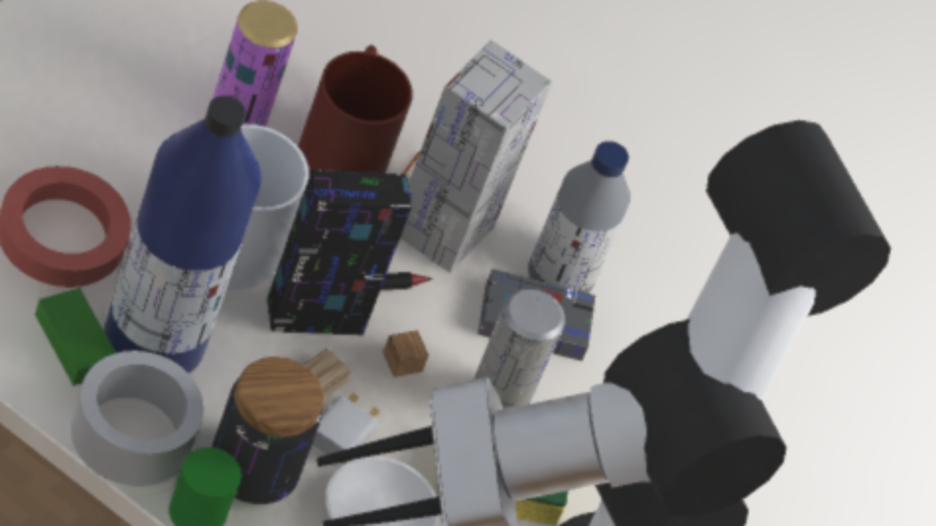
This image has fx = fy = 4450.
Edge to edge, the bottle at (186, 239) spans 0.09 m.
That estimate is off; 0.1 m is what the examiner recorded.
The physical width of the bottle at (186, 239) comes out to 0.1 m.
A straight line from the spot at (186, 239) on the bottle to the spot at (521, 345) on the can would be 0.36 m long.
